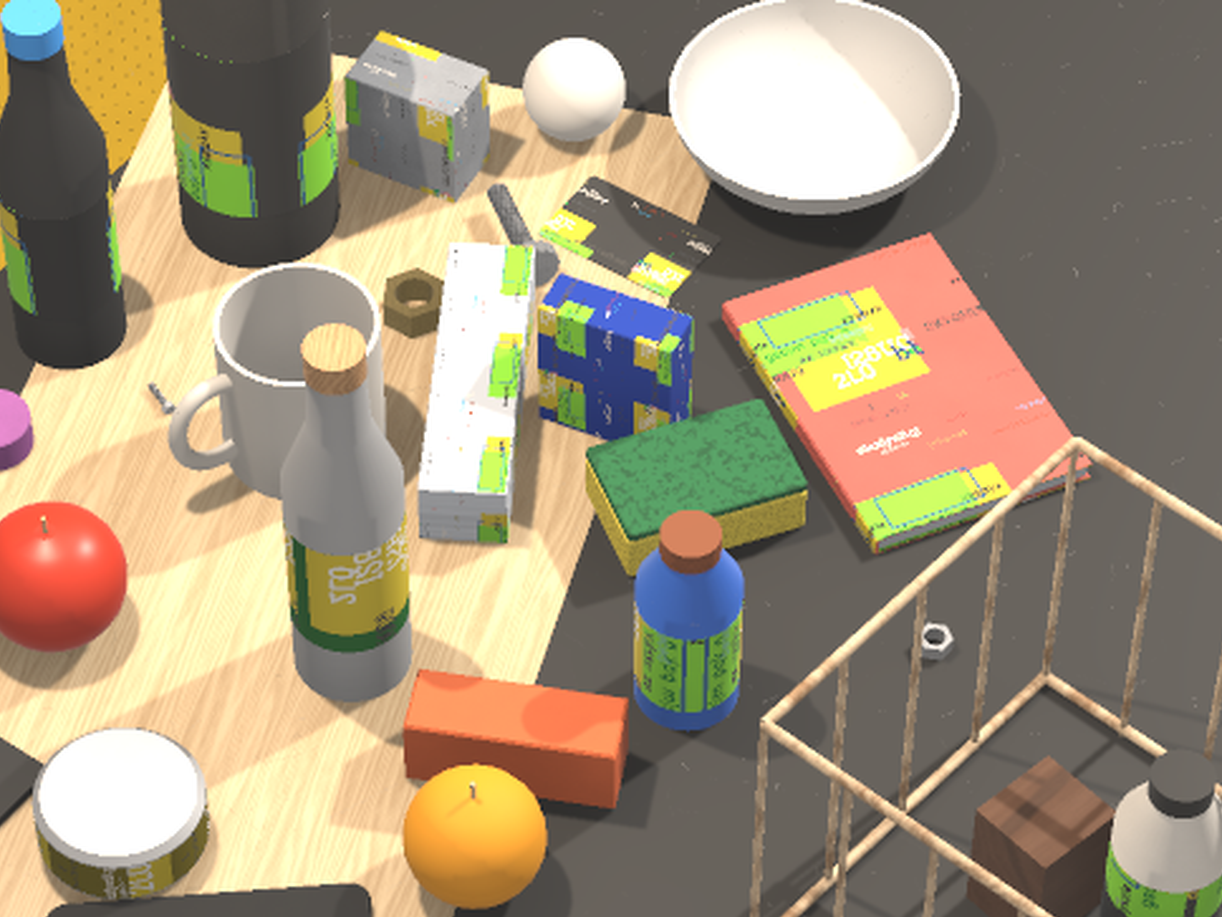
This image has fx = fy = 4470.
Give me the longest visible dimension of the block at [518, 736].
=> ~11 cm
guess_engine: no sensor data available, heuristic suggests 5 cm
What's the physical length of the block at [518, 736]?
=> ~11 cm
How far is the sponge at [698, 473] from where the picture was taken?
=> ~229 cm
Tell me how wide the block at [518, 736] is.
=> ~4 cm
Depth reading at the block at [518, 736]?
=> ~217 cm
